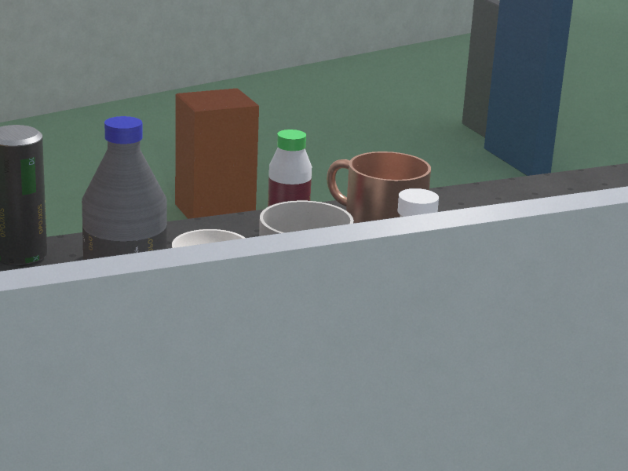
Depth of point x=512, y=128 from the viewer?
Approximately 4309 mm.
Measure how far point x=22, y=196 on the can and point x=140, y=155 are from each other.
Approximately 263 mm.
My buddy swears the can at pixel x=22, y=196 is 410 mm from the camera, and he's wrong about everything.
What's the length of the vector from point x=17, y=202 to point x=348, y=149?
Approximately 3210 mm.
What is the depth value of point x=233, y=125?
Approximately 3679 mm.
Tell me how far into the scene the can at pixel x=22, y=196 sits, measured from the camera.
Approximately 1250 mm.
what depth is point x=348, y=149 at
Approximately 4424 mm.
